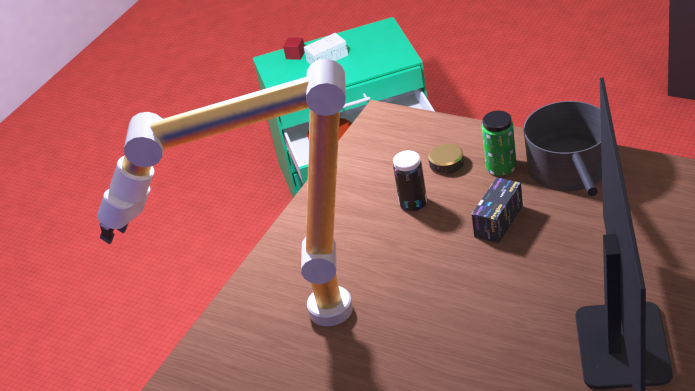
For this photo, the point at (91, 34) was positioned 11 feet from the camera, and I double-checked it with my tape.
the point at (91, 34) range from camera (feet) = 11
